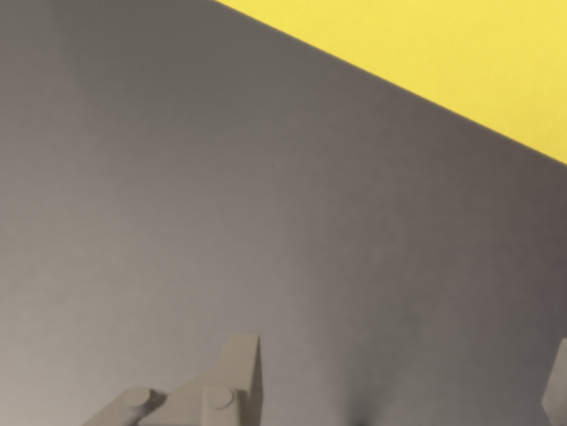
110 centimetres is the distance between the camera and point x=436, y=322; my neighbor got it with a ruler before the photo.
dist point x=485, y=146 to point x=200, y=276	64.7 centimetres
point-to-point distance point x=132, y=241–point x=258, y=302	30.5 centimetres
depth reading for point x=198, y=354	132.2 centimetres
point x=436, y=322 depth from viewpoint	110 centimetres
